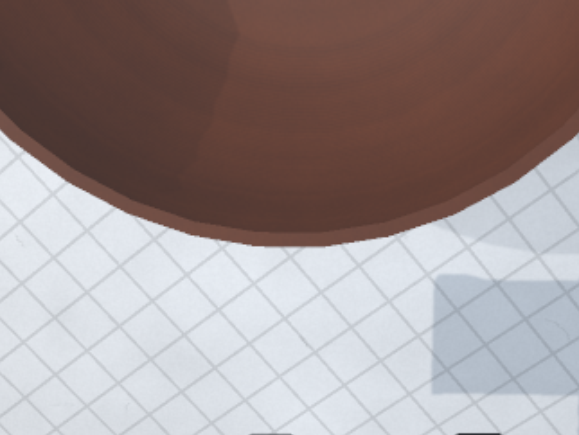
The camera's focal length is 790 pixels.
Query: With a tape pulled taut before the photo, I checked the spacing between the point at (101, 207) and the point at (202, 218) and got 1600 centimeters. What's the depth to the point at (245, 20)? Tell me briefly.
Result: Somewhere near 18 centimeters.
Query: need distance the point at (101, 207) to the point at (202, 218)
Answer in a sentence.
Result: That 1600 centimeters doesn't fit this picture. I'd estimate 6 centimeters.
